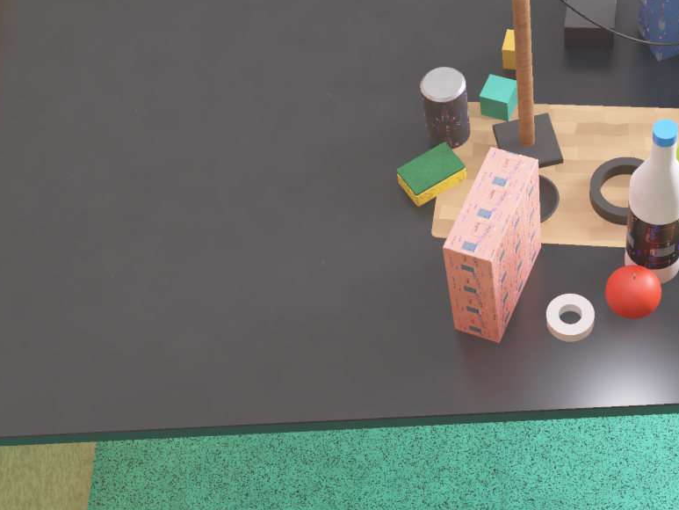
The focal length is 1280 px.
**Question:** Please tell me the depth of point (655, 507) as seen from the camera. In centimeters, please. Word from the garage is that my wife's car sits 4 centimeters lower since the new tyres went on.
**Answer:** 257 centimeters.

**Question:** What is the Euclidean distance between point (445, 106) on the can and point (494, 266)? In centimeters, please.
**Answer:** 34 centimeters.

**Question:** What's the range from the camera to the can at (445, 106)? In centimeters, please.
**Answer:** 187 centimeters.

